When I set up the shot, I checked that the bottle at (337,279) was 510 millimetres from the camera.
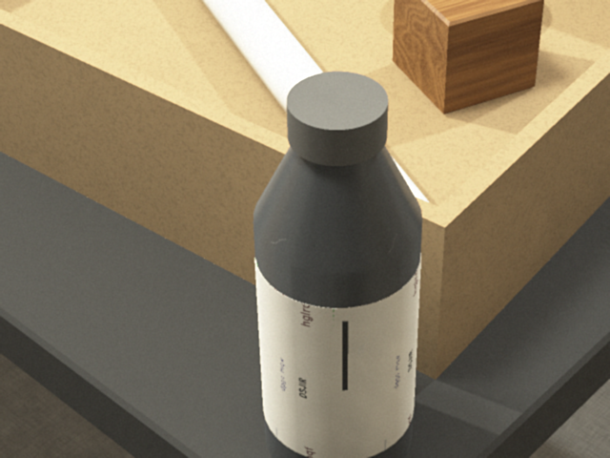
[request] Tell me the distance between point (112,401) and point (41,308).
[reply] approx. 73 millimetres
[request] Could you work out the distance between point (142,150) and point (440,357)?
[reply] approx. 185 millimetres
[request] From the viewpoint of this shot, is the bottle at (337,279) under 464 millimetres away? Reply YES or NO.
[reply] NO
